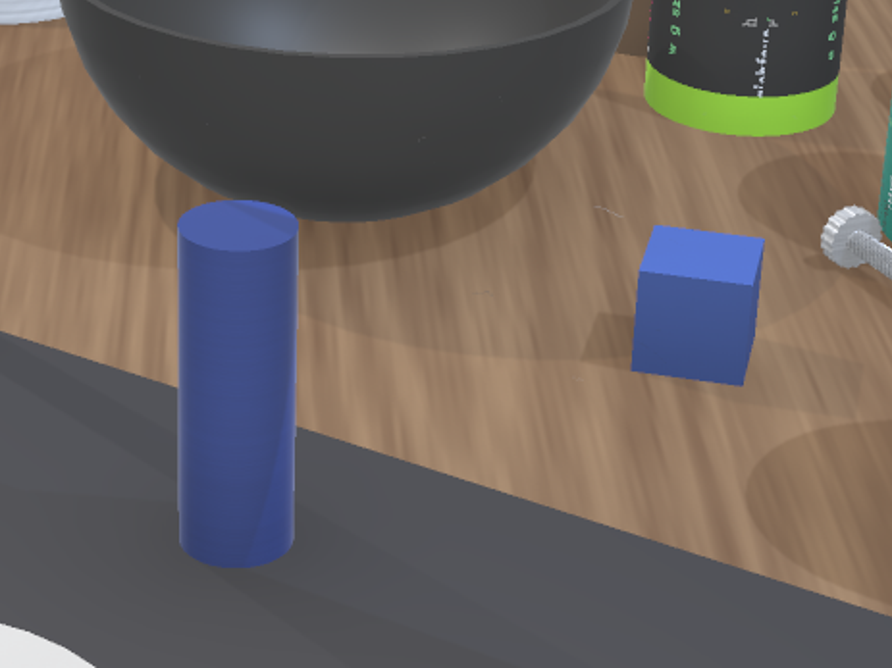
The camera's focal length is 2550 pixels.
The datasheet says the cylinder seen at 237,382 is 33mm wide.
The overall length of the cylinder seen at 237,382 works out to 106mm.
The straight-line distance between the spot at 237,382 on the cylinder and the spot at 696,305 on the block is 203mm.
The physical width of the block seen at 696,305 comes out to 39mm.
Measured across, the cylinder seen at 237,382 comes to 33mm.
